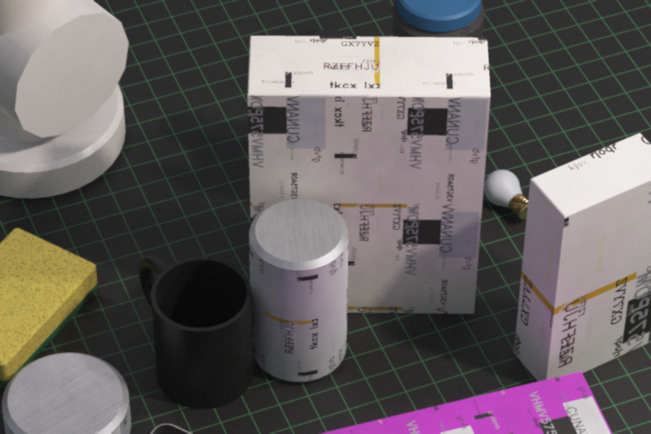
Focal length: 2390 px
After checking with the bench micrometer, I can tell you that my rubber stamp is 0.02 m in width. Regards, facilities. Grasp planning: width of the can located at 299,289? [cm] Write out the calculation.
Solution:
Depth: about 160.9 cm
Opposite edges: (251, 290), (346, 290)
Apparent size = 346 - 251 = 95 px
True size = depth * apparent size / focal length = 160.9 * 95 / 2390 = 6.4 cm
